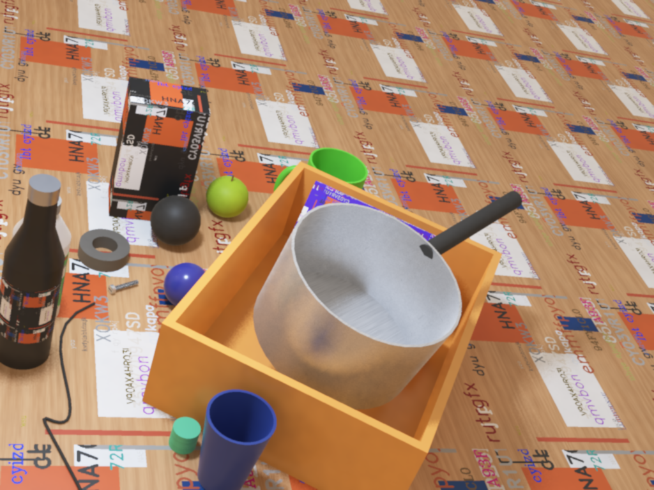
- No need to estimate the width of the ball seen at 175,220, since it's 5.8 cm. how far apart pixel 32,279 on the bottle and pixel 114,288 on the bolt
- A string stretched from pixel 32,279 on the bottle to pixel 114,288 on the bolt would measure 18.7 cm.
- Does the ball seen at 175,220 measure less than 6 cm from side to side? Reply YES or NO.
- YES
